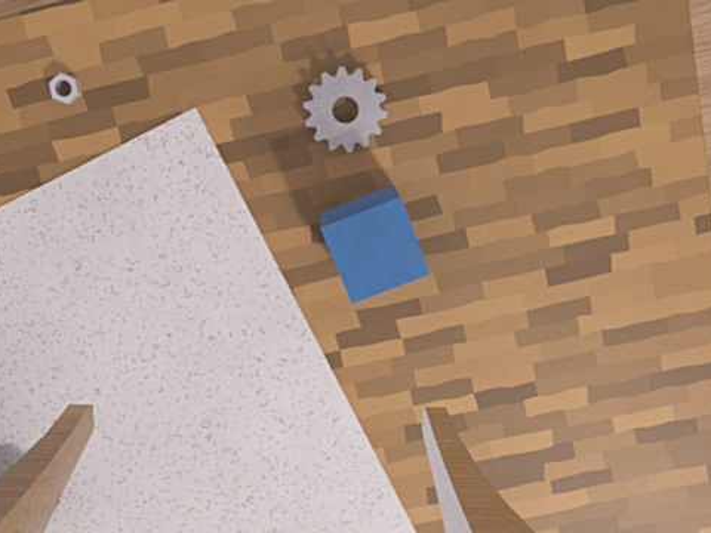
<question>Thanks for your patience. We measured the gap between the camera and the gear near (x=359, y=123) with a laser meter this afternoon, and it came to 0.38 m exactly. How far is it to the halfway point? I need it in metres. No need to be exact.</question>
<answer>0.19 m</answer>
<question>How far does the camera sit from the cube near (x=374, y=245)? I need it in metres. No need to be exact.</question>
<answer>Around 0.36 m</answer>
